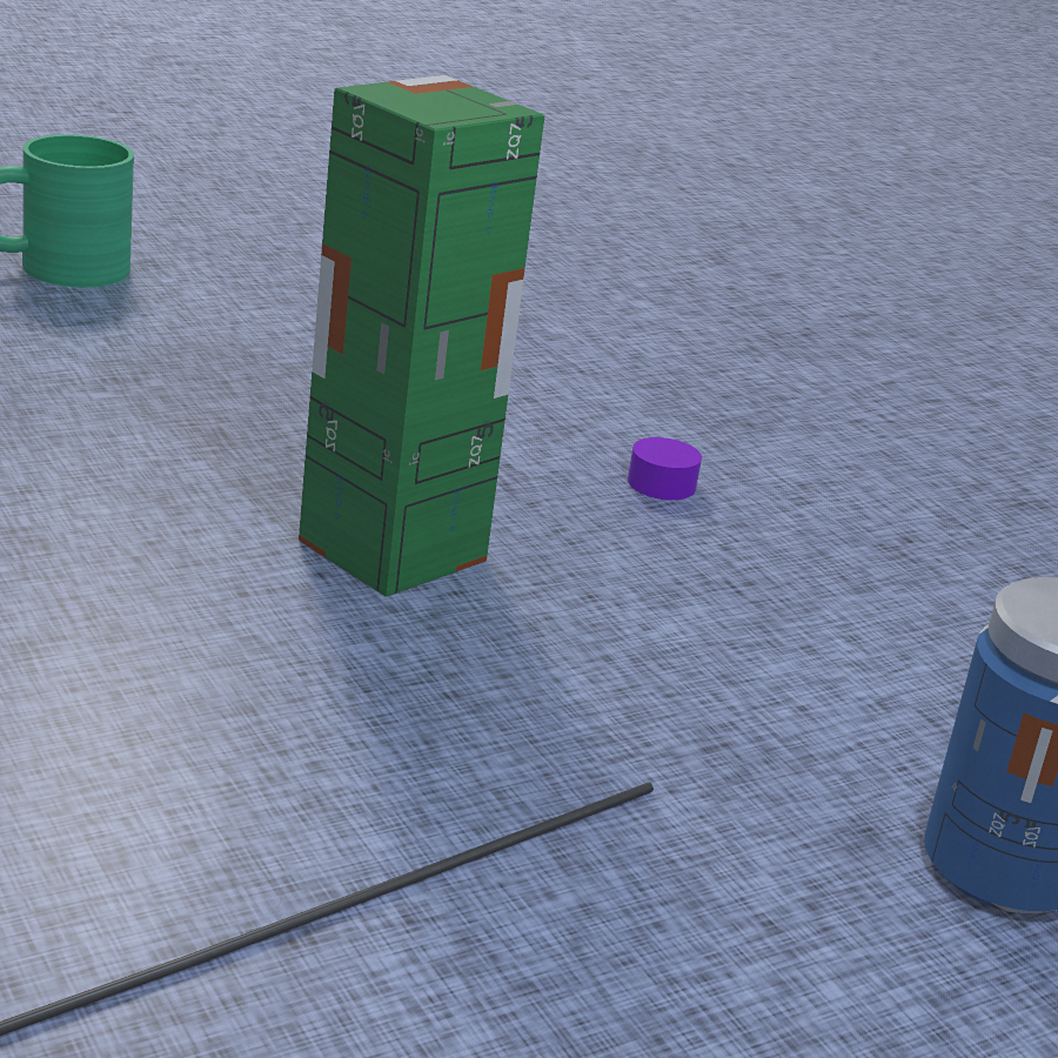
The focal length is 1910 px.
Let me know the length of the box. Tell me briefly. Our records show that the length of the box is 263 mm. 263 mm end to end.
